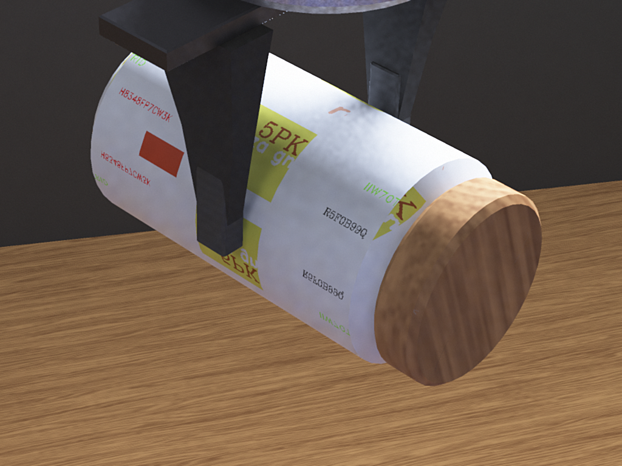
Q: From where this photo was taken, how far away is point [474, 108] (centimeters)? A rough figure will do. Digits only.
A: 303
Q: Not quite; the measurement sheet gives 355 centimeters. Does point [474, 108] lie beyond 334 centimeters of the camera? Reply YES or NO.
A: YES
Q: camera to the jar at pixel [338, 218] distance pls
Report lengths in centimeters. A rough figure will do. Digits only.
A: 52
